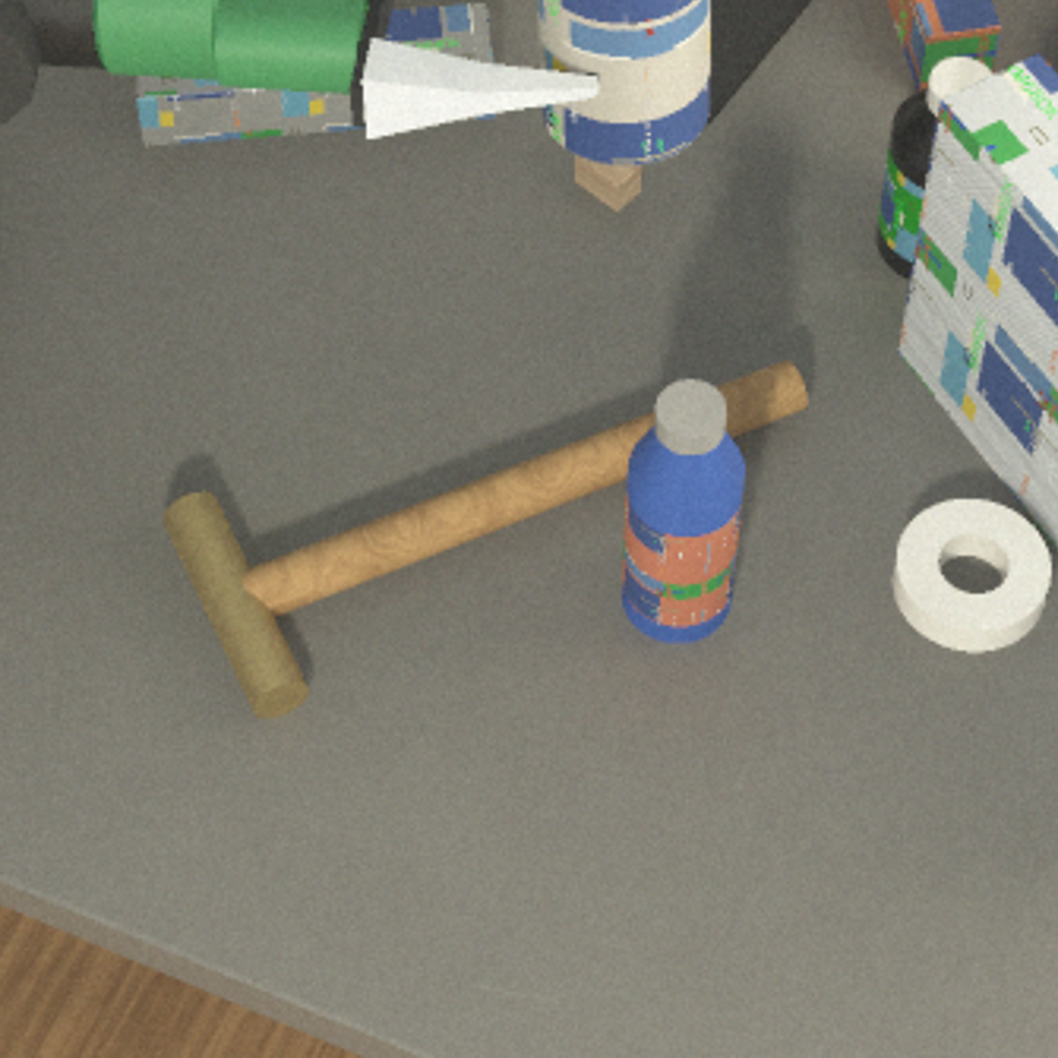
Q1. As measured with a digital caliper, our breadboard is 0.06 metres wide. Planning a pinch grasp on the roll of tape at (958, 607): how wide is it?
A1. about 0.07 metres

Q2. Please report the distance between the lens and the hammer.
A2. about 1.52 metres

